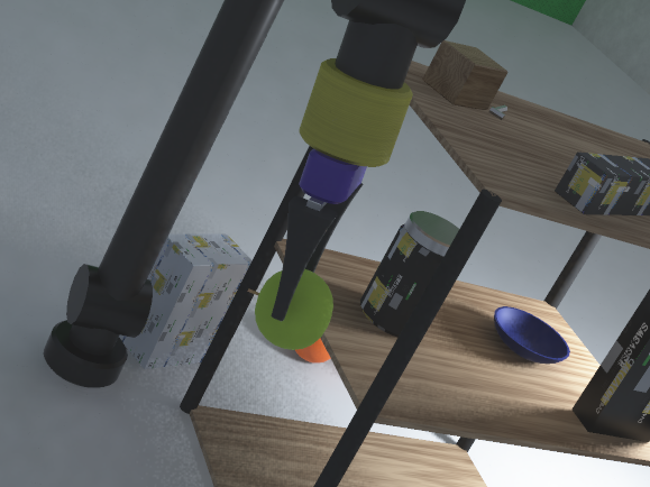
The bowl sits 56 inches from the camera.
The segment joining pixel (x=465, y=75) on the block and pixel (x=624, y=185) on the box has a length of 8 inches.
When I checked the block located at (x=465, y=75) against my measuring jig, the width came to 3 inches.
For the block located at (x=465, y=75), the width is 3 inches.
